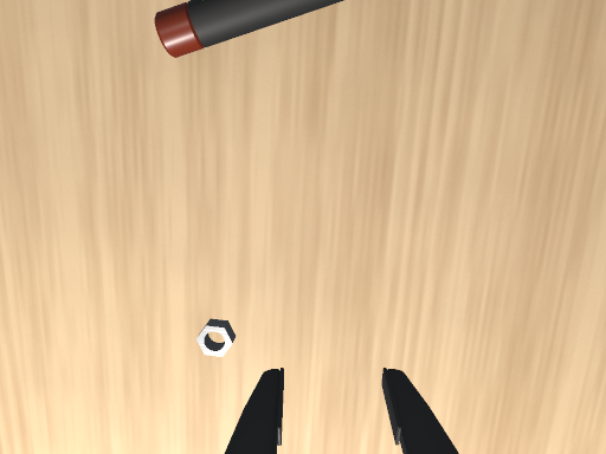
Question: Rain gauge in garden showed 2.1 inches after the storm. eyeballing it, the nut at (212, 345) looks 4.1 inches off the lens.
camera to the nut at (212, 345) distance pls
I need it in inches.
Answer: 6.9 inches

